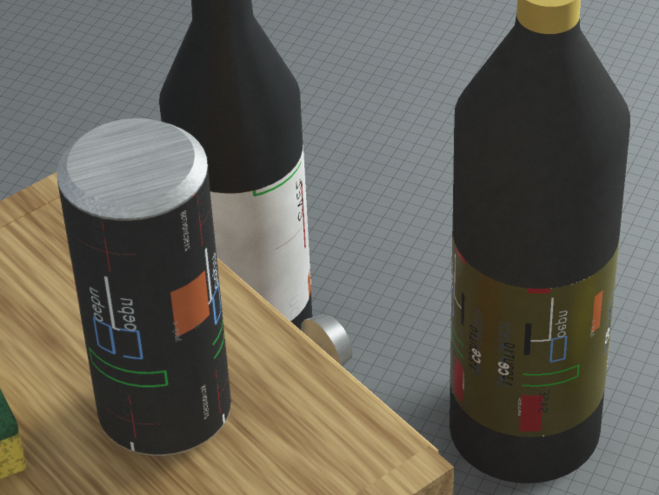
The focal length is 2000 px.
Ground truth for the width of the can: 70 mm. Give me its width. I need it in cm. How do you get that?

Actual span = 7.0 cm (your figure)
Answer: 7.0 cm
